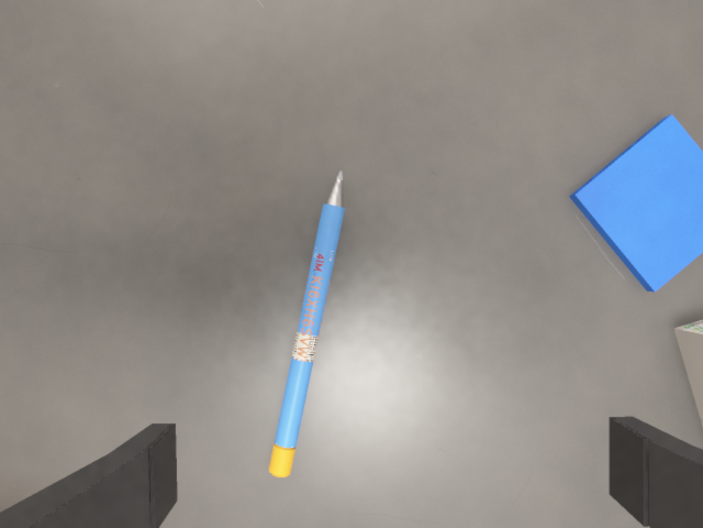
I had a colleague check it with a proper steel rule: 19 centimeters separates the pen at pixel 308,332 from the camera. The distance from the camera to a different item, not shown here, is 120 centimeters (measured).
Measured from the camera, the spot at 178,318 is 20 centimeters away.
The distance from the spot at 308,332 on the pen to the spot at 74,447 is 9 centimeters.
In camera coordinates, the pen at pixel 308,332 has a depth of 19 centimeters.
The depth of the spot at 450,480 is 20 centimeters.
